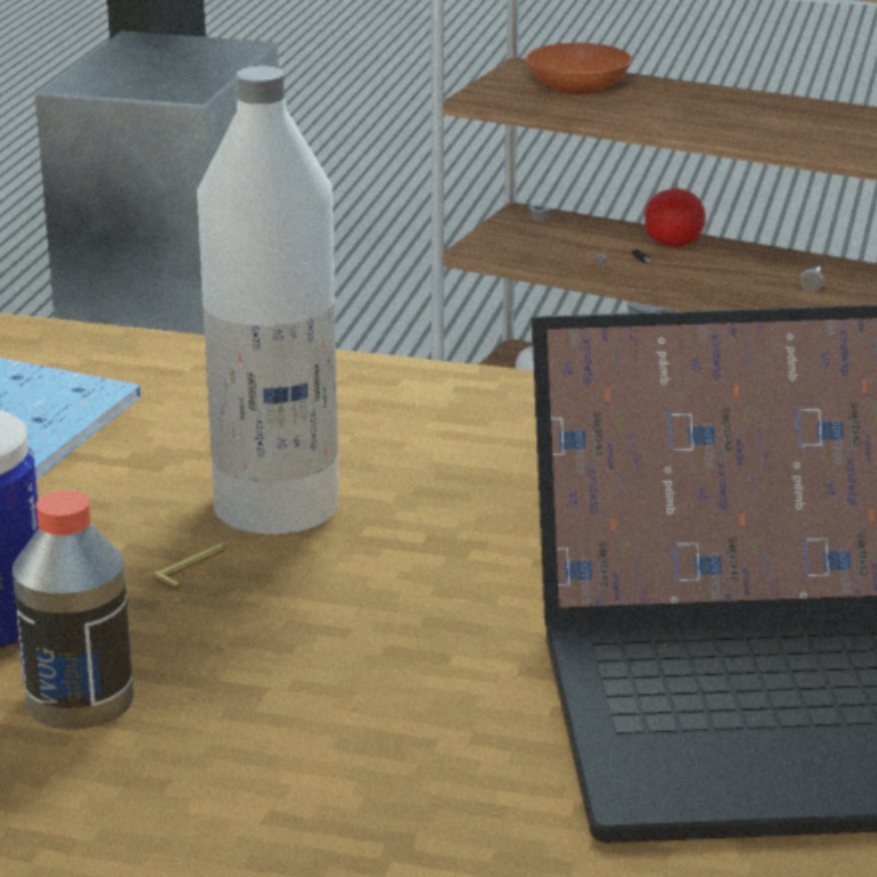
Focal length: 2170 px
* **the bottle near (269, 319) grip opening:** 0.09m
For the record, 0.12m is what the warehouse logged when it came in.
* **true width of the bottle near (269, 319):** 0.12m
